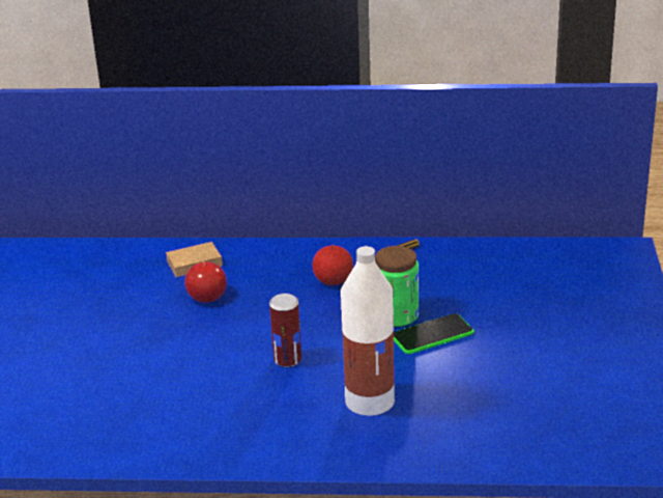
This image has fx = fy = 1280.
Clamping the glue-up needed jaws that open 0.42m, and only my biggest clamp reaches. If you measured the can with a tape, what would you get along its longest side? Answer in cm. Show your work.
Depth ~ 235.5 cm
Opposite edges: (283, 293), (288, 366)
Apparent size = sqrt((288 - 283)**2 + (366 - 293)**2) = 73 px
Actual size = depth * apparent size / focal length = 235.5 * 73 / 1280 = 13.4 cm
